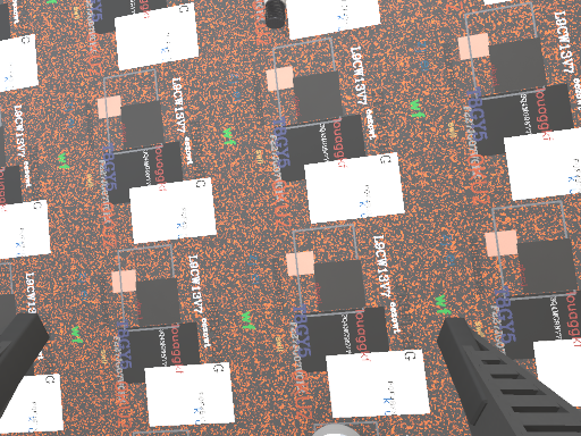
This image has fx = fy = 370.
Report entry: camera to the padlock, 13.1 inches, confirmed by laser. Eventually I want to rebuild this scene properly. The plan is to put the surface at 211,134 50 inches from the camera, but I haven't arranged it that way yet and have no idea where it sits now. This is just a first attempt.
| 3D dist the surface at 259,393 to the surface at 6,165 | 12.9 inches |
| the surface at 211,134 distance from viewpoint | 13.1 inches |
